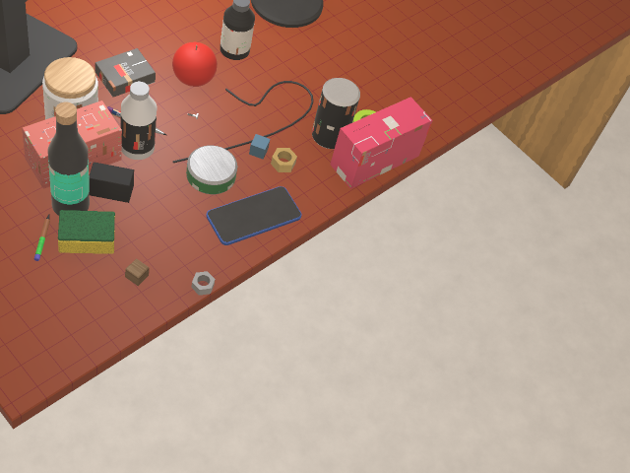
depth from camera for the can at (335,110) Approximately 1.73m
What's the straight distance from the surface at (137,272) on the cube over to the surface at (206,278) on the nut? Approximately 0.11m
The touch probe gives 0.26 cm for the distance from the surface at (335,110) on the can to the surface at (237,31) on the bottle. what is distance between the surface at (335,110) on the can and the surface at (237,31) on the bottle It looks closer to 0.26m, so I'd double-check that 0.26 cm.
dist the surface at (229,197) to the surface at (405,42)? Approximately 0.54m
